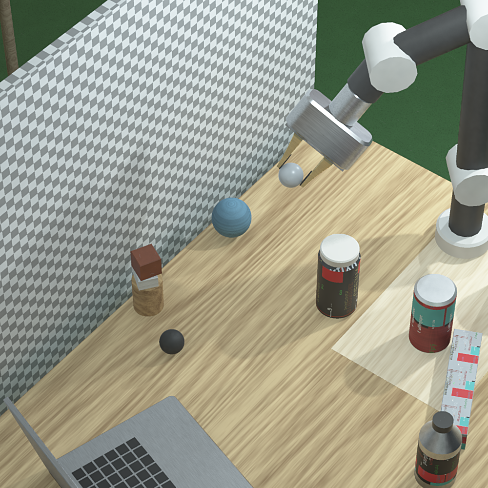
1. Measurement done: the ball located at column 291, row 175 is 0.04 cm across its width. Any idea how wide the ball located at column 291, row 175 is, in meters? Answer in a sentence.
That 0.04 cm doesn't fit this picture. I'd estimate 0.04 meters.
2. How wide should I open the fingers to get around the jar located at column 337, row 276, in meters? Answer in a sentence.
I'd put it at 0.06 meters.
